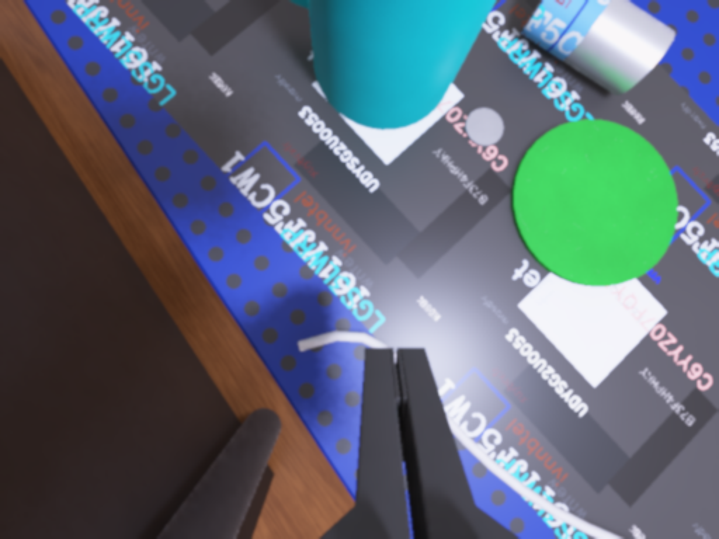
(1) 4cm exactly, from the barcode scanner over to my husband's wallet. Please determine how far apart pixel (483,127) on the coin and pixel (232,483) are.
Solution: Just about 61.3cm.
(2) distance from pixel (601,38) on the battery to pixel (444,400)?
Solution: roughly 19cm
